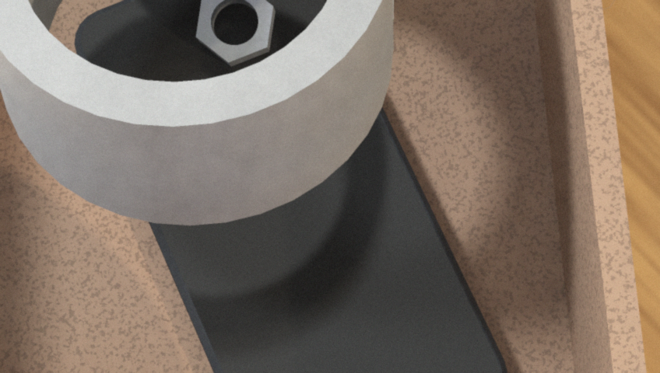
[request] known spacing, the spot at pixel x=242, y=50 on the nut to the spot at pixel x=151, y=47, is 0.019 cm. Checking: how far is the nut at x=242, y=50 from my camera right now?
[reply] approximately 58 cm
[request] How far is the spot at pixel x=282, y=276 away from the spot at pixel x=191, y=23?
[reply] approximately 8 cm
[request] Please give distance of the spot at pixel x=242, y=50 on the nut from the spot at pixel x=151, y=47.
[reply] I think there's been a mix-up: it looks like 3 cm, not 0.019 cm.
